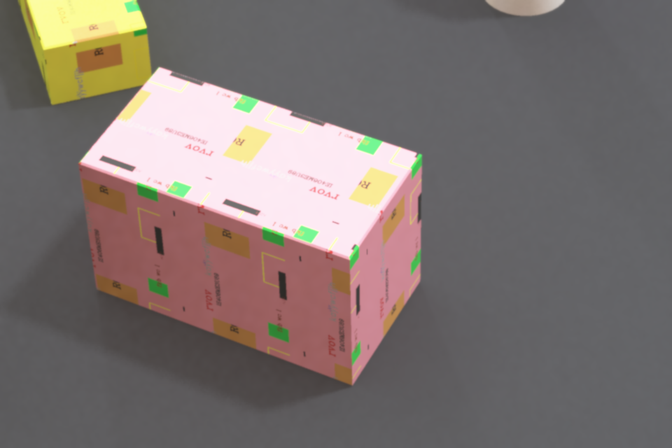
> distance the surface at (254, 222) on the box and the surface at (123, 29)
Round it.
19 centimetres.
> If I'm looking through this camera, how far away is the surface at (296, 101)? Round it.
103 centimetres.
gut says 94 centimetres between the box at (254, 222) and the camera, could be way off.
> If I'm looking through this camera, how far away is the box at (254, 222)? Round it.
86 centimetres.
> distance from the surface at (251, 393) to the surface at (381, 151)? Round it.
11 centimetres.
